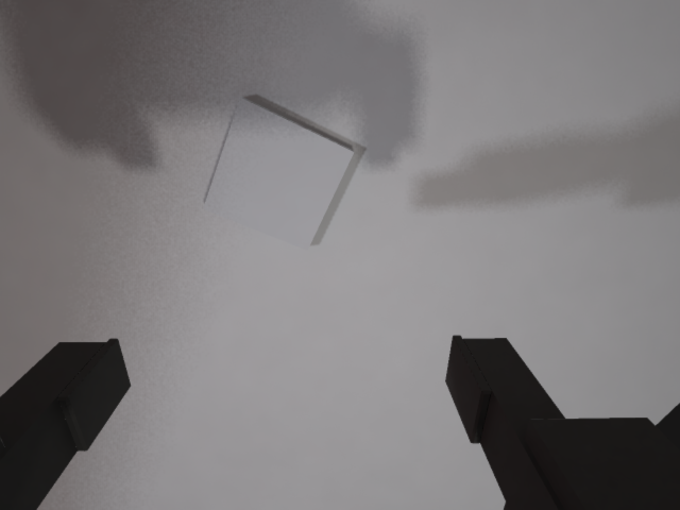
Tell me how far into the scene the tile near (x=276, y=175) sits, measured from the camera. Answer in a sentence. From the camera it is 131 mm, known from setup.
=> I'll go with the given 131 mm.
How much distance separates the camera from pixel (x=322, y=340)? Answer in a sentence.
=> That's 168 mm.
